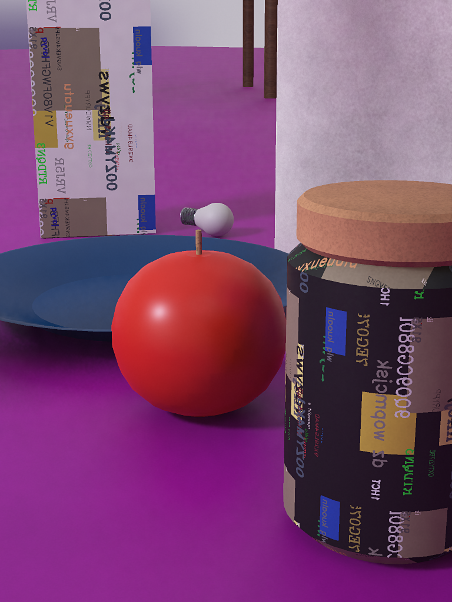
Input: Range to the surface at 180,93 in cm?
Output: 220.4 cm
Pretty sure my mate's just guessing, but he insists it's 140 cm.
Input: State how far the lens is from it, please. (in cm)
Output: 220.4 cm
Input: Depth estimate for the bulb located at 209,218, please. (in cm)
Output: 71.8 cm
